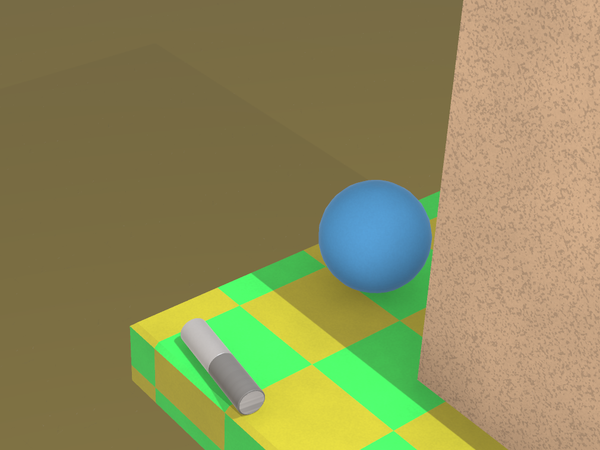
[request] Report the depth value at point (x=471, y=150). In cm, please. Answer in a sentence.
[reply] It's about 38.6 centimeters away.
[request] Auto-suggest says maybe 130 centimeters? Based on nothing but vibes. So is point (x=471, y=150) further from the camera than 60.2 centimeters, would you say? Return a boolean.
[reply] false
